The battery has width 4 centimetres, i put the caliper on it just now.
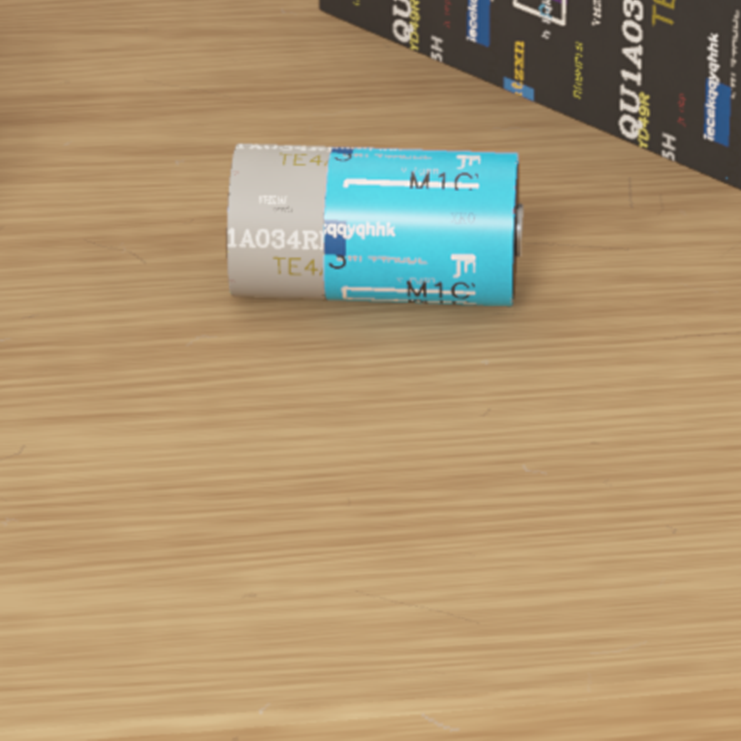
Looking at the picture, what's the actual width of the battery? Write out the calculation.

Real size = 4.0 cm (your figure)
No estimate is needed, so the answer is 4.0 cm.
